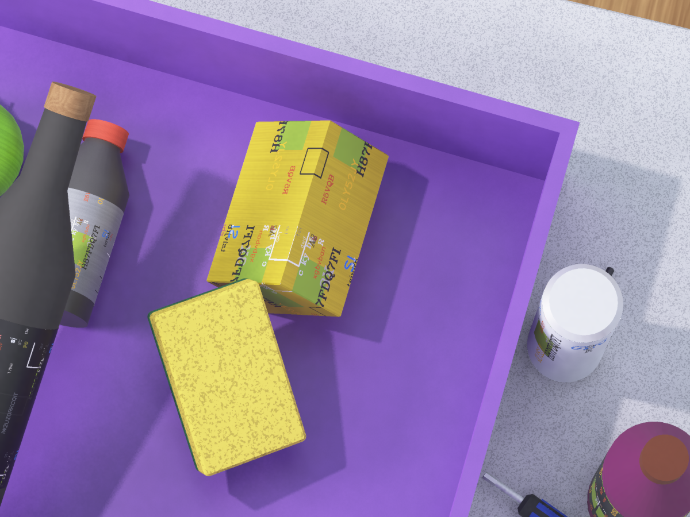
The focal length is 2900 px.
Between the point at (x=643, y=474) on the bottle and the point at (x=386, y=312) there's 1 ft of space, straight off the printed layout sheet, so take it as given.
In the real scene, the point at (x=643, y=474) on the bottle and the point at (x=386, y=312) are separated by 1 ft, point to point.
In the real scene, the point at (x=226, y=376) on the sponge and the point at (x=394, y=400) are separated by 0.6 ft, point to point.
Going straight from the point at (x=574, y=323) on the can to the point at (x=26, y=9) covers 1.7 ft.
